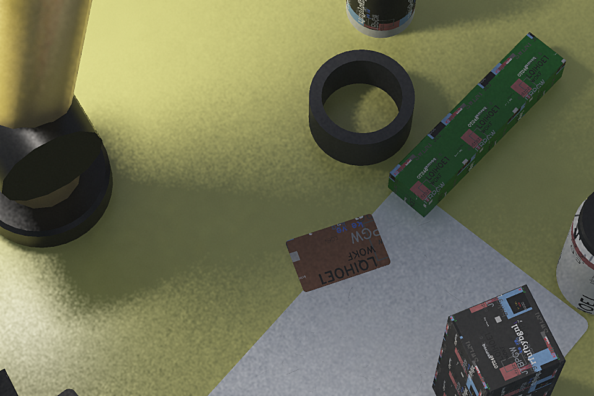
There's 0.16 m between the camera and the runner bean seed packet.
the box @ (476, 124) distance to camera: 1.7 m
